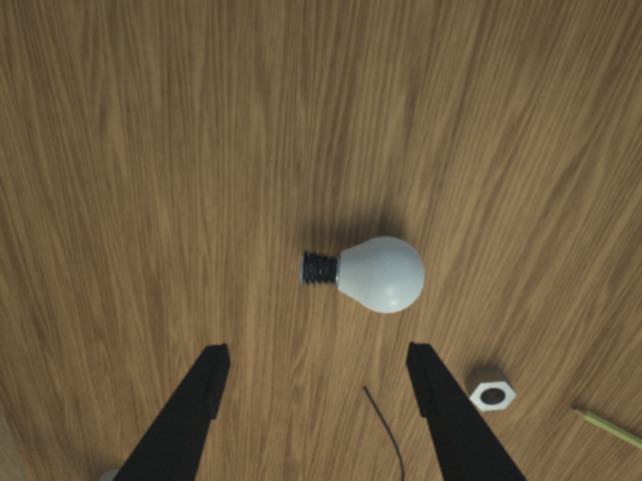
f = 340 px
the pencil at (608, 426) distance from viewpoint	29.3 cm
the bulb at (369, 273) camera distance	20.8 cm
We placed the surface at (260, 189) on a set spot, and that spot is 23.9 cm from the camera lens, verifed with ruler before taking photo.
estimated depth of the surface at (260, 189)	23.9 cm
